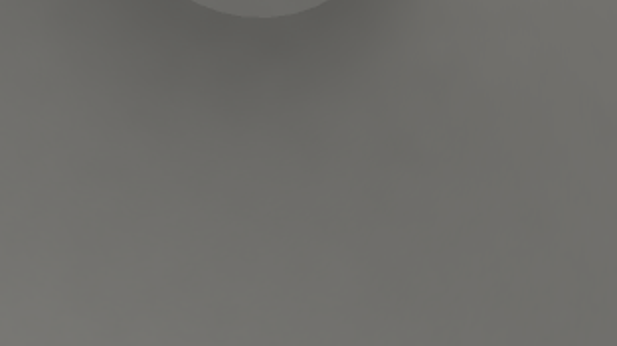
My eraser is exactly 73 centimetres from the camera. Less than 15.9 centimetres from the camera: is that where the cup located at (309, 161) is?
yes
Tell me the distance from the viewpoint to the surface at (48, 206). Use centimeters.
8.8 centimetres
